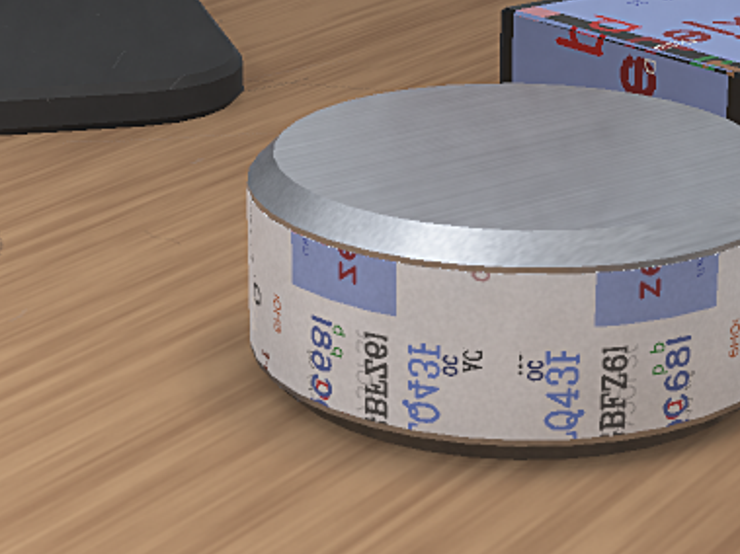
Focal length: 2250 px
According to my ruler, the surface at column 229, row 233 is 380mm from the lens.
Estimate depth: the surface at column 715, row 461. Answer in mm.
It's 294mm away.

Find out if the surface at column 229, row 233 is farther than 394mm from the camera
no

